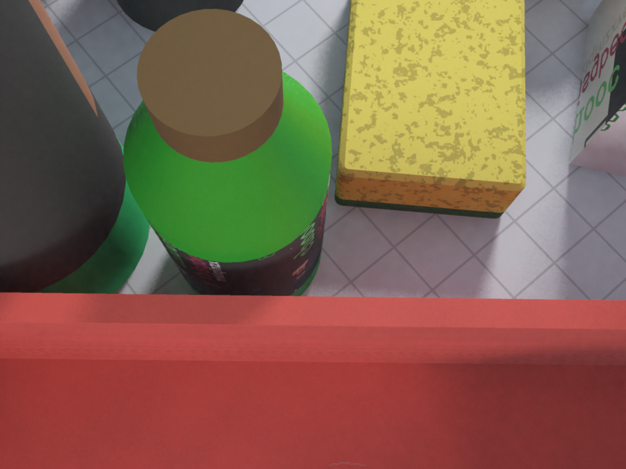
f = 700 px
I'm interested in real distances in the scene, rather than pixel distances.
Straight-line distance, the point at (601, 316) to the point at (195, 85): 0.12 metres.
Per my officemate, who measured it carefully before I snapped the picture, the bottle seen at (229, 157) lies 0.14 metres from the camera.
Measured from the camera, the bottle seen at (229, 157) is 0.14 metres away.
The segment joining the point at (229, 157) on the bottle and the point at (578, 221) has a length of 0.16 metres.
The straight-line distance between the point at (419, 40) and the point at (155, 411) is 0.15 metres.
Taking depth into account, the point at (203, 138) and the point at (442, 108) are 0.12 metres apart.
